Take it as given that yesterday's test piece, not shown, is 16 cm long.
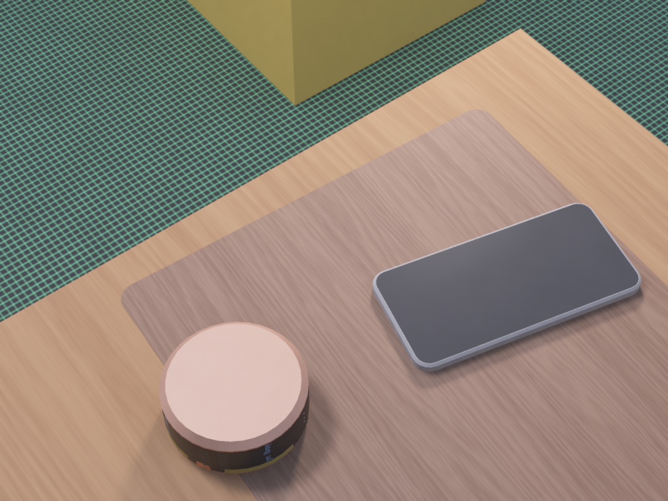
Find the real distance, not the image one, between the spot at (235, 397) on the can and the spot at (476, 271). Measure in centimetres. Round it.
I'd say 18 cm.
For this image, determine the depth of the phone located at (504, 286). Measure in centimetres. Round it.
Maybe 75 cm.
